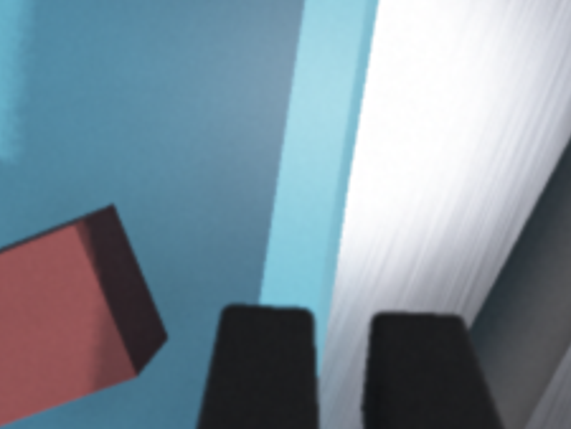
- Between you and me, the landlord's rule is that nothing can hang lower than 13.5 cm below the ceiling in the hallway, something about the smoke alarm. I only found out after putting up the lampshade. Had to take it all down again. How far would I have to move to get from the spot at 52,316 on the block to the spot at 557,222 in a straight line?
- Straight-line distance, the spot at 52,316 on the block to the spot at 557,222: 8.4 cm.
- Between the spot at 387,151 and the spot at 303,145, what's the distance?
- Between the spot at 387,151 and the spot at 303,145, the distance is 5.9 cm.
